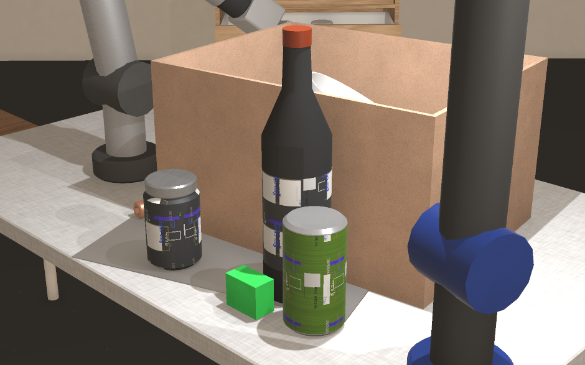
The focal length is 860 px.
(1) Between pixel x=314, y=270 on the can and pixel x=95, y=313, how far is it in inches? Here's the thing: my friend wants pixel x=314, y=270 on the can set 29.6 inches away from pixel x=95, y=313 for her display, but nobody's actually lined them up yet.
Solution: 55.9 inches.
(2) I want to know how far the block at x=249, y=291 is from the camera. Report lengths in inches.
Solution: 36.3 inches.
